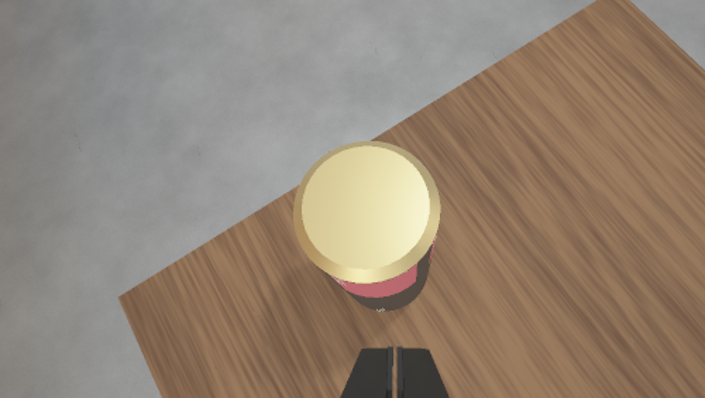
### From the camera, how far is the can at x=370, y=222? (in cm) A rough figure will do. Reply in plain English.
The camera is 16 centimeters from the can at x=370, y=222.

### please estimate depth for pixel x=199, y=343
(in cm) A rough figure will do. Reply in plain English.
I'd estimate 29 centimeters.

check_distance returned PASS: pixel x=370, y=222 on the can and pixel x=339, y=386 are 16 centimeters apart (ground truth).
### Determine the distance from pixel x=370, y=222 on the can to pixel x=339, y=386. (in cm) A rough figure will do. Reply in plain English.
The stated value is 16 centimeters.

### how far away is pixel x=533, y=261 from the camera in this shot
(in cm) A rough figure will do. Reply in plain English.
30 centimeters from the camera.

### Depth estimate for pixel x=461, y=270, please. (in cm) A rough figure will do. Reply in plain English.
That's 30 centimeters.

